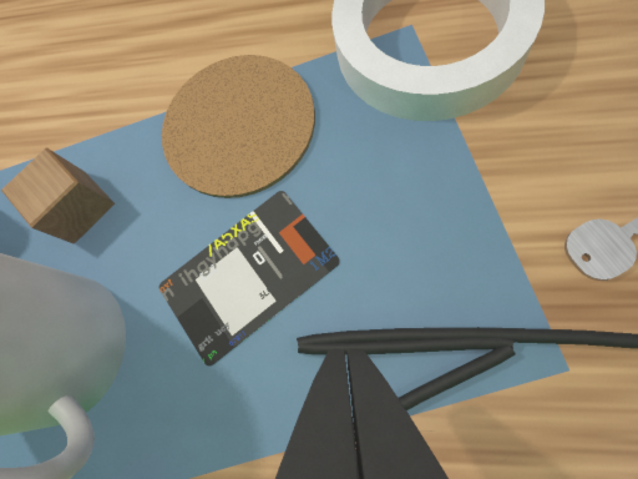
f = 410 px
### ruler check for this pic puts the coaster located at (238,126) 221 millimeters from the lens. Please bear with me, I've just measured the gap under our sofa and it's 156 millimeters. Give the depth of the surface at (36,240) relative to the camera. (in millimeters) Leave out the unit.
226

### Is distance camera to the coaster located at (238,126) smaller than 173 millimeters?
No.

